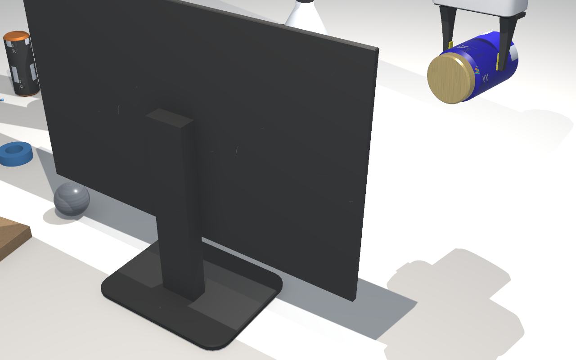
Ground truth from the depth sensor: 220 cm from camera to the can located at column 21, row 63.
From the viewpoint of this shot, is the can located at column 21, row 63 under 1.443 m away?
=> no
